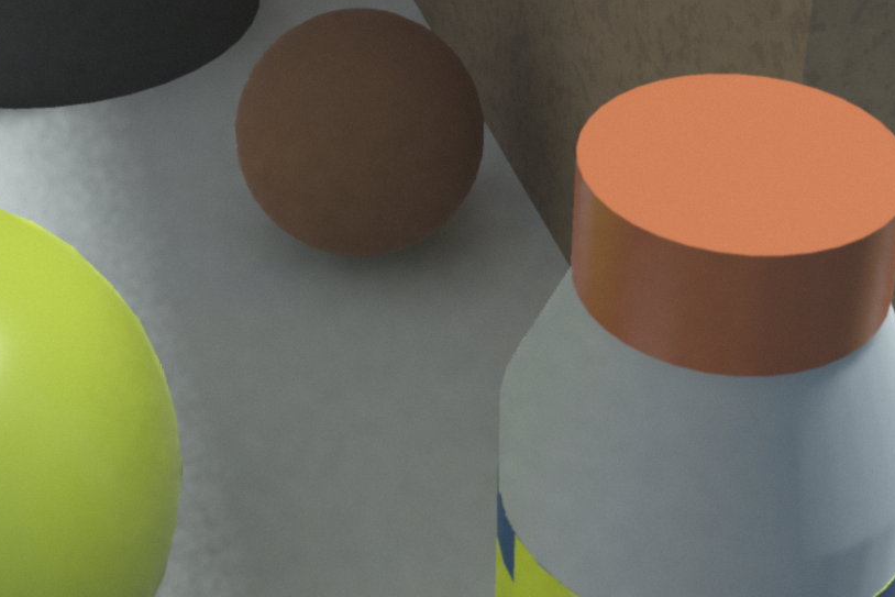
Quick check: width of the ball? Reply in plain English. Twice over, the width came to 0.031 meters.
0.031 meters

